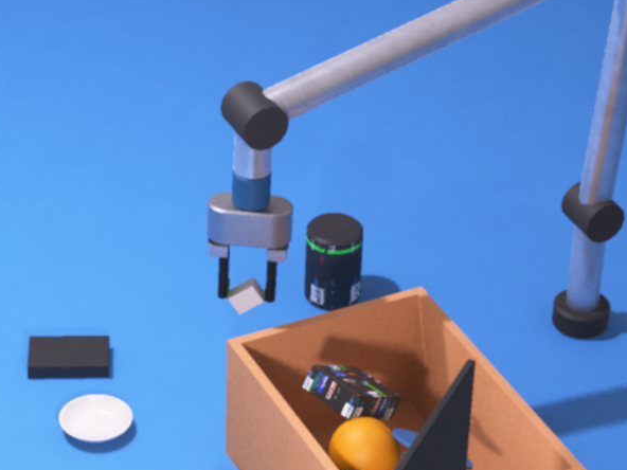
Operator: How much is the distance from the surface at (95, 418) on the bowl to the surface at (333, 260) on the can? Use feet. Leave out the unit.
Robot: 1.3
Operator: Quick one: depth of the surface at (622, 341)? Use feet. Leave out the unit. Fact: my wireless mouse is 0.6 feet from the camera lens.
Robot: 10.4
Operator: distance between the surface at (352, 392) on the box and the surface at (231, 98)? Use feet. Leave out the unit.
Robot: 1.2
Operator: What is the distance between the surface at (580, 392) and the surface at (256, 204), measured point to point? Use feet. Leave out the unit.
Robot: 1.8
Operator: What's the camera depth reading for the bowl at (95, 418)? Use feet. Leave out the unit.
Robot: 9.8
